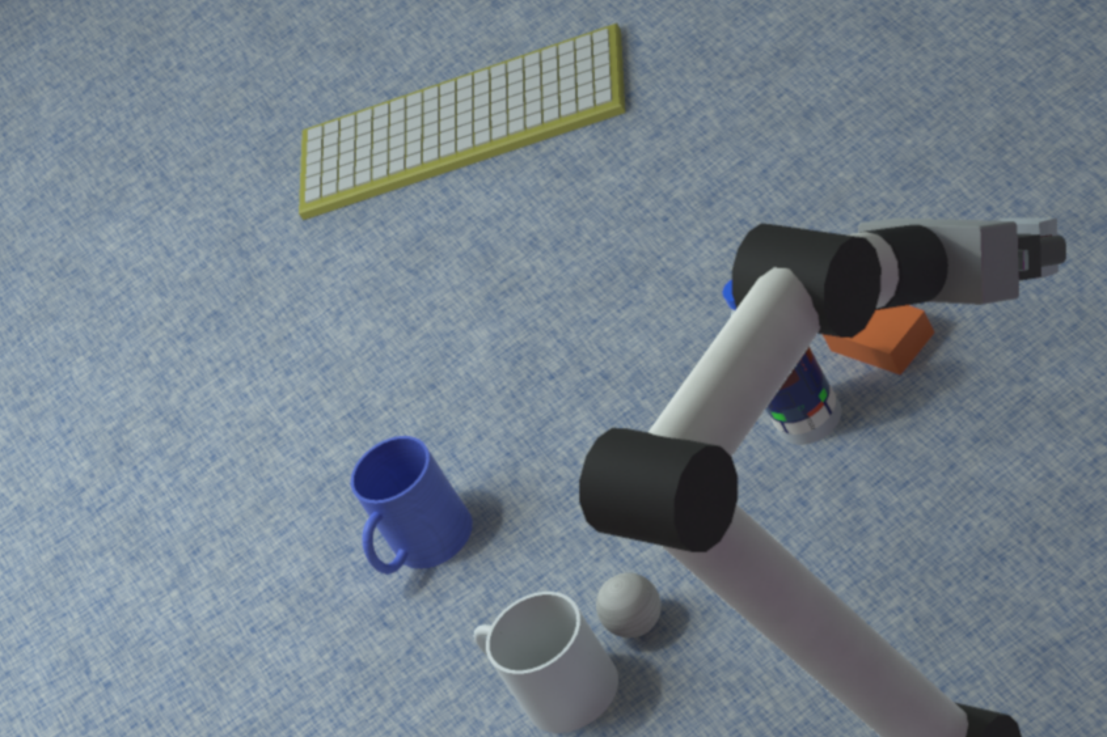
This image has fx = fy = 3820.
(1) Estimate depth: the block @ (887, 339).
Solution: 11.2 feet
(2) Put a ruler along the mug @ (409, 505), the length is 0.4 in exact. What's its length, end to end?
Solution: About 0.4 feet, going by the photo. Is 0.4 in a typo?
